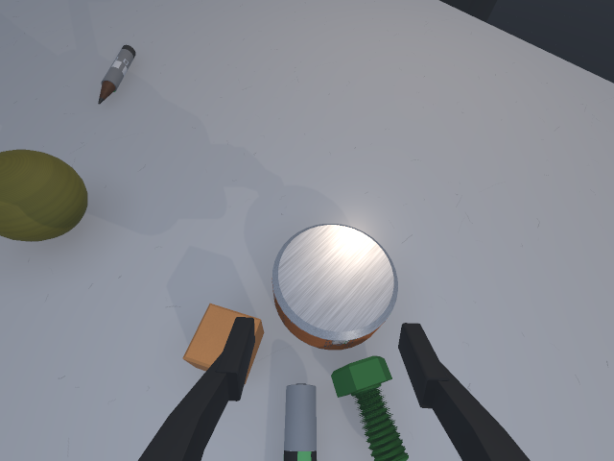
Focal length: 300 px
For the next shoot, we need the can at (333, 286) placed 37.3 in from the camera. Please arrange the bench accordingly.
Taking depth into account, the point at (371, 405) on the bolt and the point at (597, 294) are 8.4 in apart.
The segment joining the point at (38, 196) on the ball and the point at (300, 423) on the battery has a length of 8.6 in.
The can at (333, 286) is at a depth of 7.7 in.
